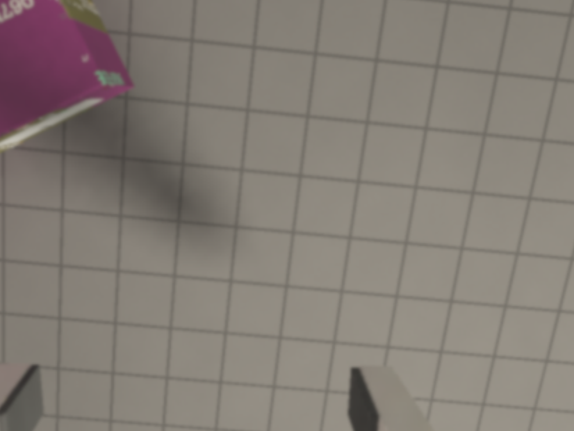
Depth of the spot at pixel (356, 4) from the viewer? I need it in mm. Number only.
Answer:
152
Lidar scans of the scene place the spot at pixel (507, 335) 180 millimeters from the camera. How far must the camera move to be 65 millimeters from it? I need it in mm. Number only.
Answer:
115
